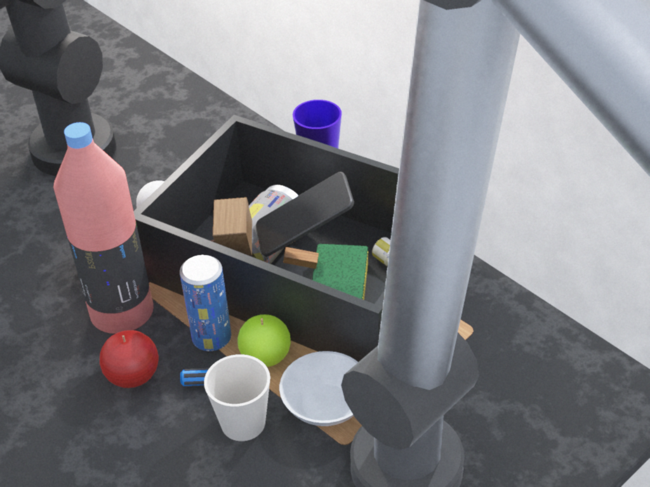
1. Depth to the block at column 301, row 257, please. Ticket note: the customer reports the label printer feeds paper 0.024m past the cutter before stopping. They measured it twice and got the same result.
1.39m
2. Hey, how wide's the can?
0.05m
